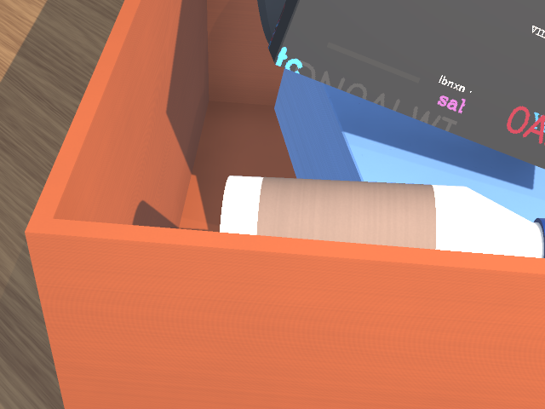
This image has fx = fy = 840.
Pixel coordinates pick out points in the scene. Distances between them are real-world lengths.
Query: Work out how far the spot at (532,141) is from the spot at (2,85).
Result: 50 cm
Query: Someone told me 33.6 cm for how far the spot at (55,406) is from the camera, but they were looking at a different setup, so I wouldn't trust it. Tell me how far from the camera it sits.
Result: 50.1 cm
